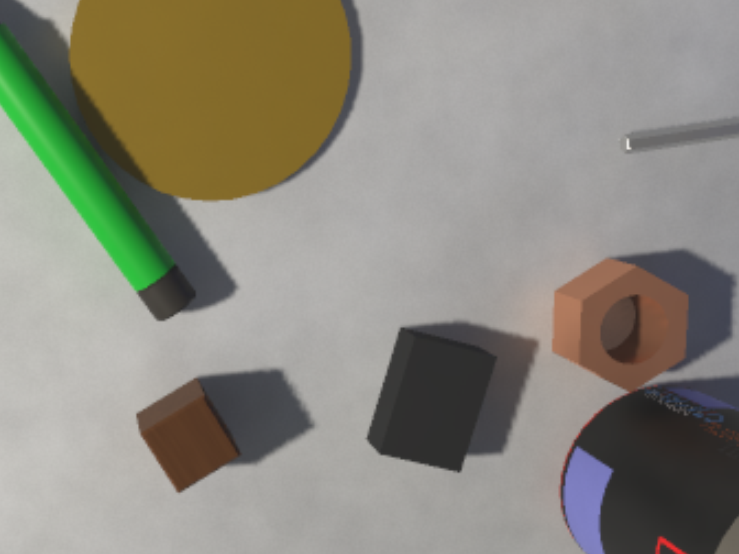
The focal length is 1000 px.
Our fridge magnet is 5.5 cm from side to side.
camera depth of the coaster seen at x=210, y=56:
32.5 cm.
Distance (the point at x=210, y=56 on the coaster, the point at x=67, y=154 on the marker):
5.8 cm.
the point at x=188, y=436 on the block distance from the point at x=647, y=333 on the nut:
16.9 cm.
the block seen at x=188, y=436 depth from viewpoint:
32.1 cm.
